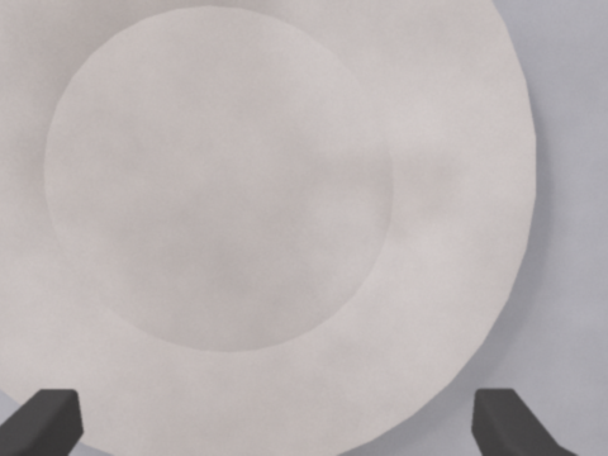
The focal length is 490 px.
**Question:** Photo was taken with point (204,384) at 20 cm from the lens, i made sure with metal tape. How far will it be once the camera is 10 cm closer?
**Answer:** Going by the figure you gave, it's 10 cm.

